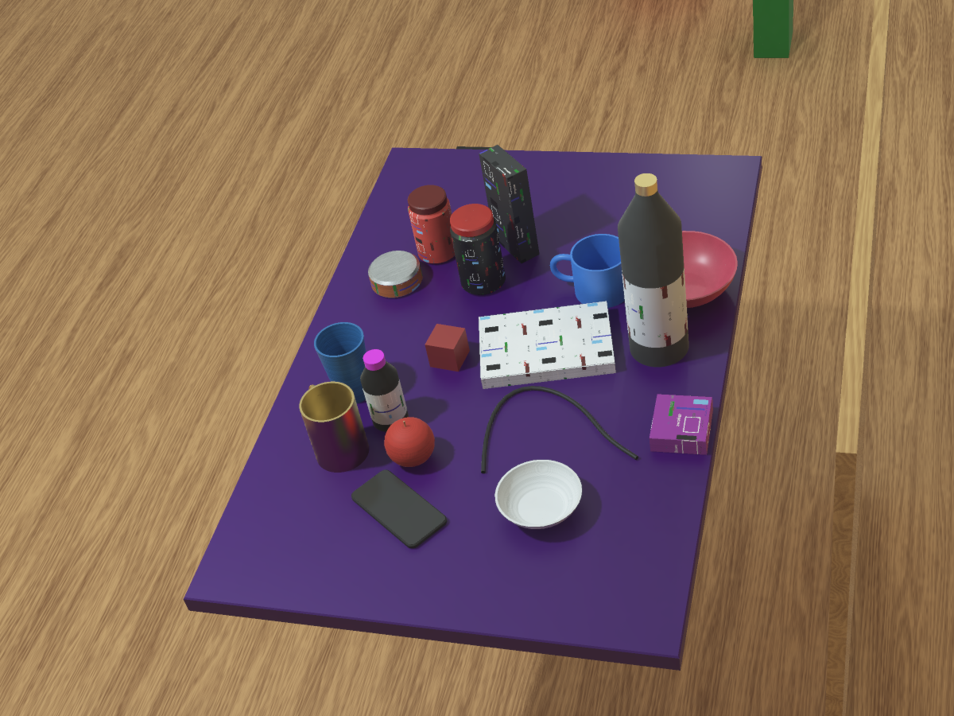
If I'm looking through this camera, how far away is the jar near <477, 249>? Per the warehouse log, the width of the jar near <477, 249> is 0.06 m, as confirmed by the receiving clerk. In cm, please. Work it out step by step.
Physical span ~ 6.0 cm, as given
Opposite edges: (455, 253), (499, 244)
Apparent span = sqrt((499 - 455)**2 + (253 - 244)**2) = 45 px
Focal length ~ 1410 px
Depth = focal length * physical span / apparent span = 1410 * 6.0 / 45 = 188.0 cm
